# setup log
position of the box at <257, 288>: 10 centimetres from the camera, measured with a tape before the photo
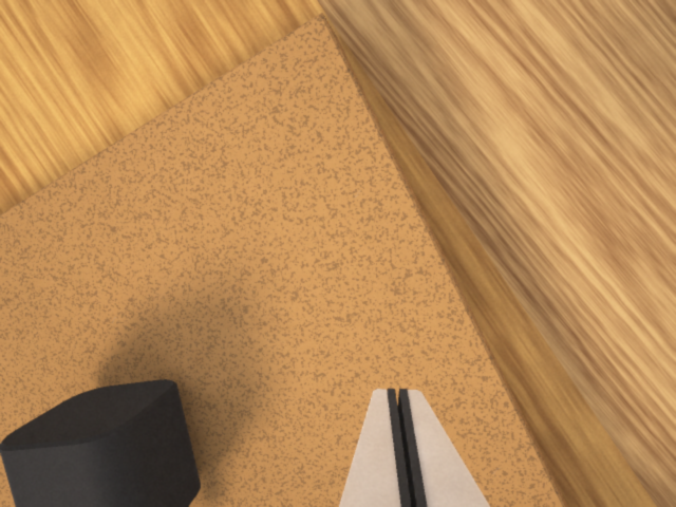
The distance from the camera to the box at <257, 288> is 10 centimetres.
